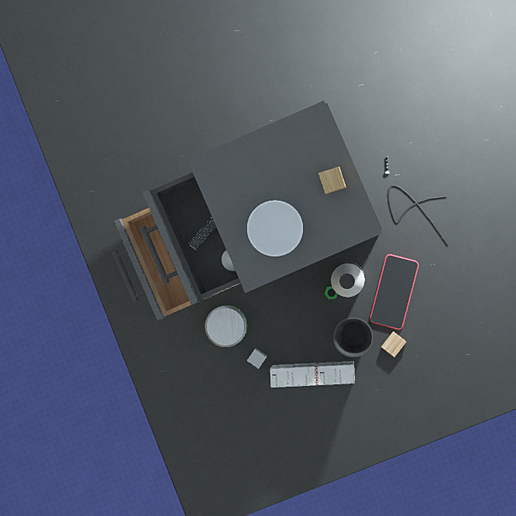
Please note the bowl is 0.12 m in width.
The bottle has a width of 0.09 m.
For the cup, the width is 0.11 m.
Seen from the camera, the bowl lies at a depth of 3.34 m.
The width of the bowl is 0.12 m.
